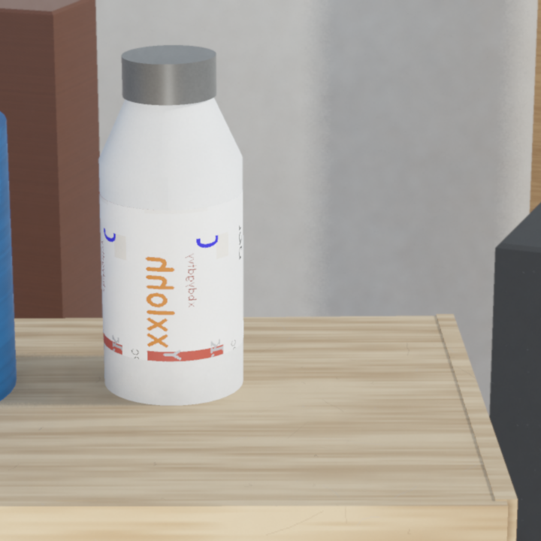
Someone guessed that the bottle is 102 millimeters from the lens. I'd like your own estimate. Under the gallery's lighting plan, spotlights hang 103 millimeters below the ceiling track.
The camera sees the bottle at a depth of 643 millimeters.
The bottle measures 45 millimeters across.
